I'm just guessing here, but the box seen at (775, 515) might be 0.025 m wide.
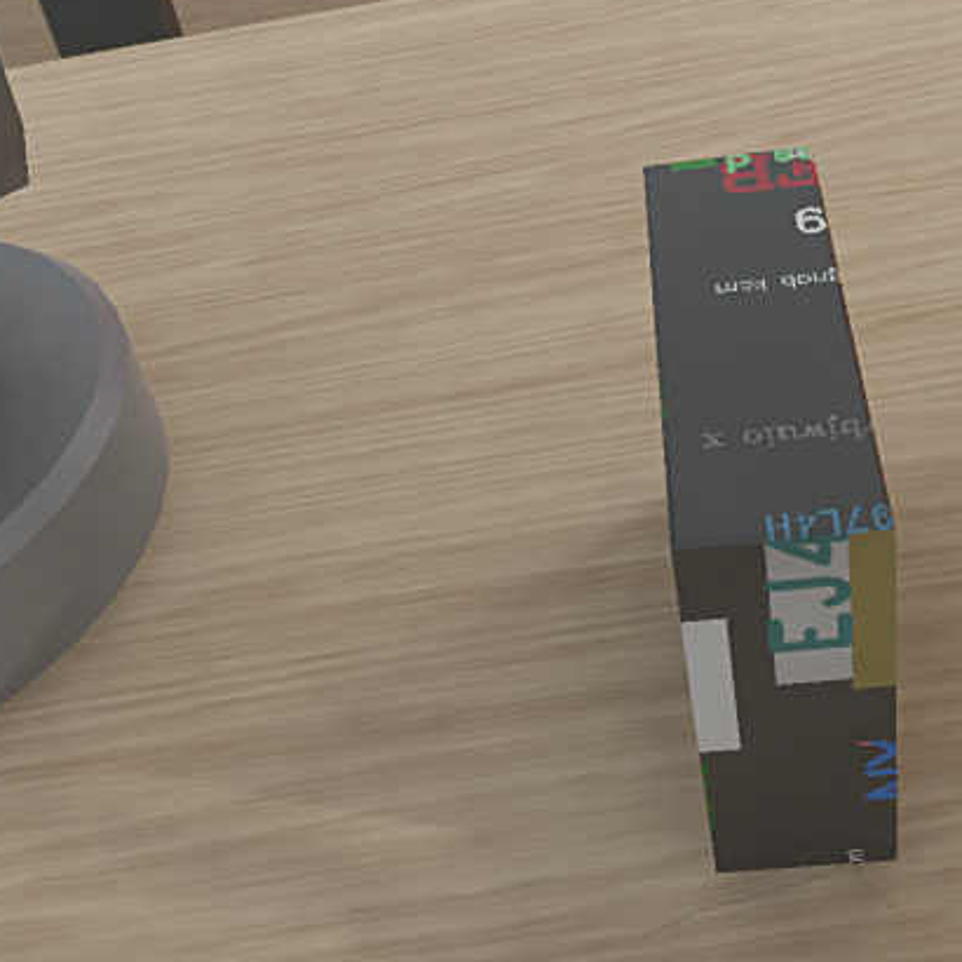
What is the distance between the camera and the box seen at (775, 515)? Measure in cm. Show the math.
True span ≈ 2.7 cm
Endpoints: (670, 521), (887, 499)
Apparent span = sqrt((887 - 670)^2 + (521 - 499)^2) = 218 px
Focal length ≈ 1600 px
Depth = focal length * true span / apparent span = 1600 * 2.7 / 218 = 19.8 cm
